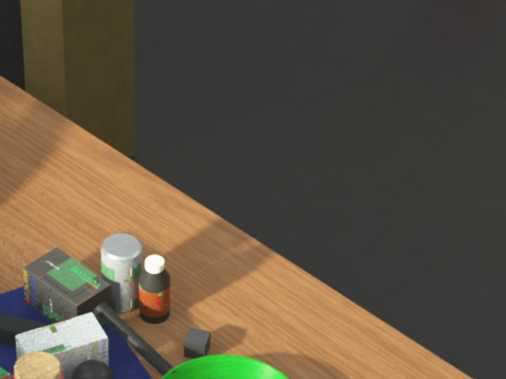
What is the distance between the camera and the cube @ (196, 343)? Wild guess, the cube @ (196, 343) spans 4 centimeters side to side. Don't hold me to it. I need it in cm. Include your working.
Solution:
True size ≈ 4.1 cm
Edge pixels: (184, 342), (209, 344)
Size in pixels = √((209 − 184)² + (344 − 342)²) = 25 px
Focal length ≈ 1880 px
Depth = focal length × true size / size in pixels = 1880 × 4.1 / 25 = 308.3 cm
